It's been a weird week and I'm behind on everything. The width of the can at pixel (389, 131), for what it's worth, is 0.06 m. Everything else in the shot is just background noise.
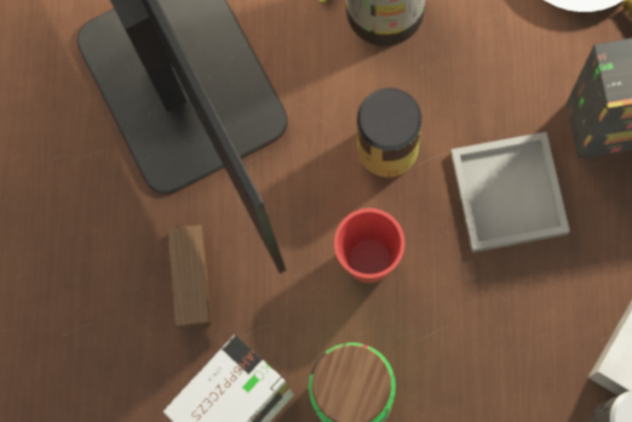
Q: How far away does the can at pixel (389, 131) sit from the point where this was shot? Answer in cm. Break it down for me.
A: Actual size = 6.0 cm (given)
Endpoints: (357, 132), (420, 132)
Size in the image = 420 - 357 = 63 px
Focal length ≈ 1390 px
Depth = focal length × actual size / size in the image = 1390 × 6.0 / 63 = 132.4 cm
